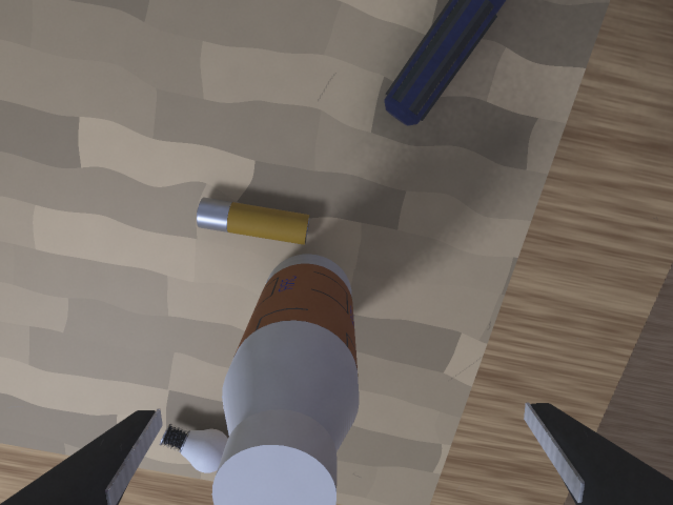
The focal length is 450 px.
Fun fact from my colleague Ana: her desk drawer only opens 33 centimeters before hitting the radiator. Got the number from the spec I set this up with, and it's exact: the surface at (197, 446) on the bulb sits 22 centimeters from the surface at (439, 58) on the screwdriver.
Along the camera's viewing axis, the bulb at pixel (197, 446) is 23.6 centimeters out.
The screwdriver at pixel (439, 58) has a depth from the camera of 17.9 centimeters.
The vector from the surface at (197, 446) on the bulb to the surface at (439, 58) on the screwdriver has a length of 22 centimeters.
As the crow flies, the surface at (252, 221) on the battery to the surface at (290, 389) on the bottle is 9.8 centimeters.
